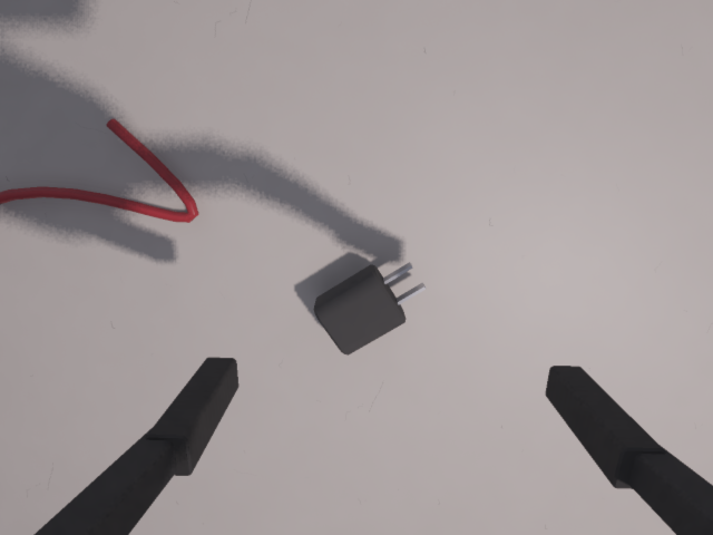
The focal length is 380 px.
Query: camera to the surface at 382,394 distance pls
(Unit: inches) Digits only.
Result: 8.7
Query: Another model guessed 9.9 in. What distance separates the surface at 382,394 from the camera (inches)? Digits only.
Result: 8.7
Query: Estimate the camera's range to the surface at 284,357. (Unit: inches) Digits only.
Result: 8.4
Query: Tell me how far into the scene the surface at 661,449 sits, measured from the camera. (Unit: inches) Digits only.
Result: 3.5
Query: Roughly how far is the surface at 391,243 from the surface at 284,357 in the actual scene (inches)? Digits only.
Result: 3.4
